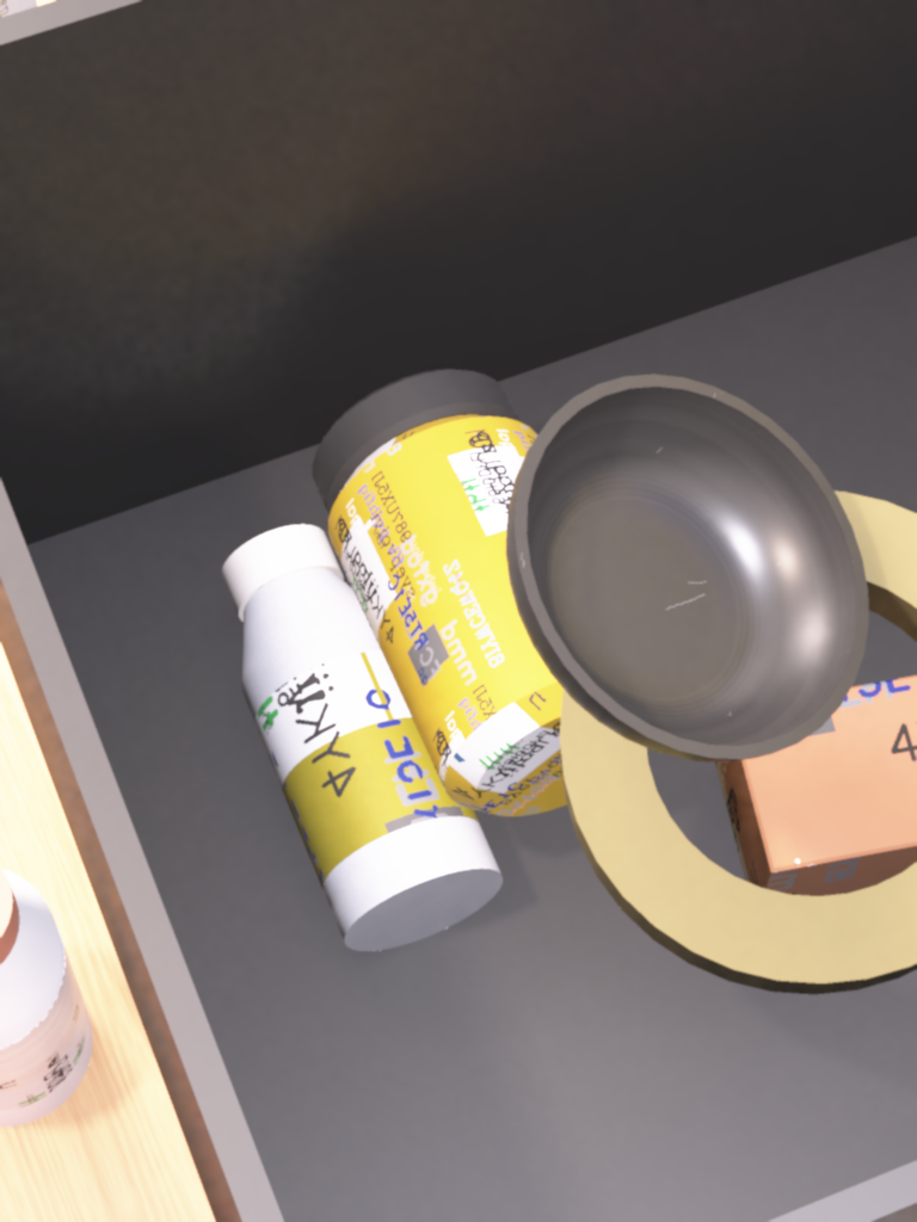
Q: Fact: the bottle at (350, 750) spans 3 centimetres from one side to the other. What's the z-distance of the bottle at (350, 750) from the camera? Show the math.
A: Actual span = 3.0 cm (as stated)
Endpoints: (273, 766), (406, 709)
Span in pixels = sqrt((406 - 273)^2 + (766 - 709)^2) = 145 px
Focal length ≈ 2800 px
Depth = focal length * actual span / span in pixels = 2800 * 3.0 / 145 = 57.9 cm
